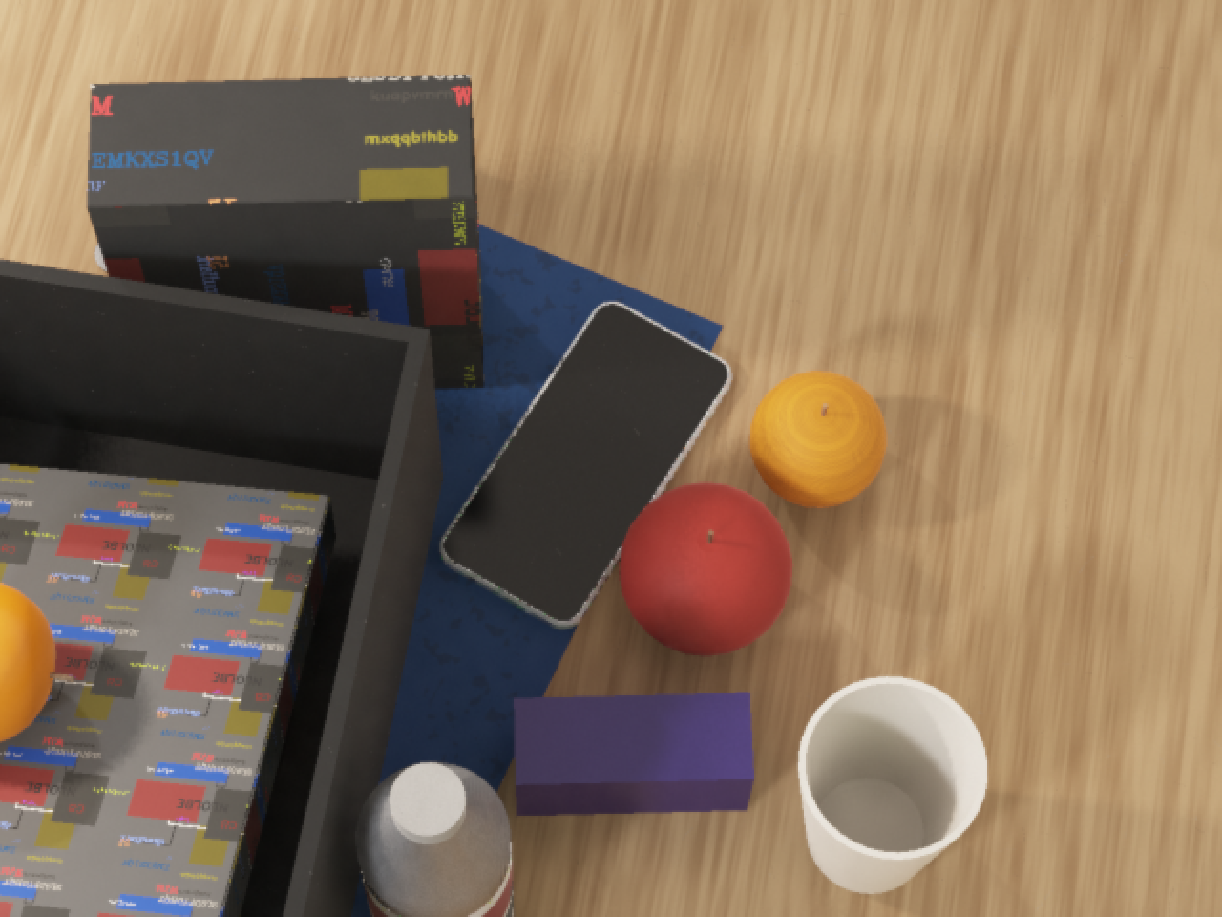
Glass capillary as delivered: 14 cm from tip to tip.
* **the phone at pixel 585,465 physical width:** 8 cm
